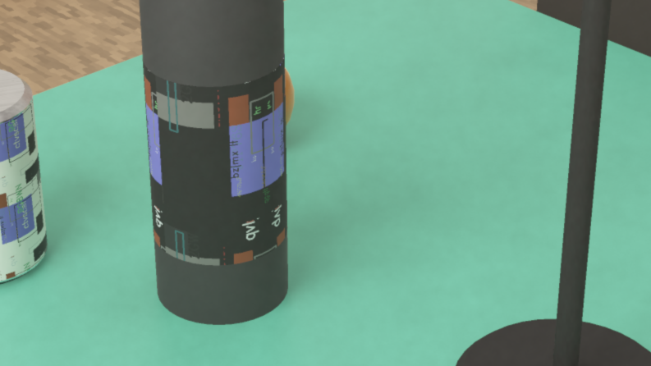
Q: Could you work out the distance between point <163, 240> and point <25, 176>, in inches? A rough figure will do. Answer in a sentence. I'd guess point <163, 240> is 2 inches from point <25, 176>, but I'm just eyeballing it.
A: The segment joining point <163, 240> and point <25, 176> has a length of 4 inches.
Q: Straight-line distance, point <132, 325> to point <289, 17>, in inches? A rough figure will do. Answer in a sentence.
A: In the real scene, point <132, 325> and point <289, 17> are separated by 16 inches, point to point.
